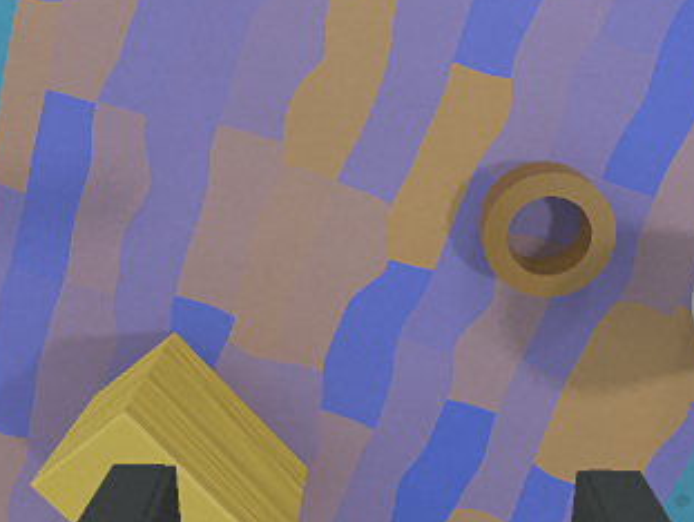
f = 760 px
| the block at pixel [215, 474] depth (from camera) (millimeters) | 295 |
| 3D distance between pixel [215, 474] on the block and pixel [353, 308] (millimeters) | 86 |
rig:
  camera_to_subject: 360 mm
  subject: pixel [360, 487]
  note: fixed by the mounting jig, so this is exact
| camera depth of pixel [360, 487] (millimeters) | 360 |
